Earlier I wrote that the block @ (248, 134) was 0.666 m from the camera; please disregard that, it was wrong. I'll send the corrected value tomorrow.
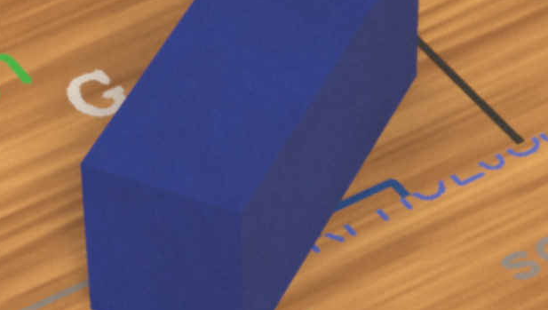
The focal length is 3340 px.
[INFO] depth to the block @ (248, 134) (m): 0.848
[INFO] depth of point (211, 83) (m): 0.862
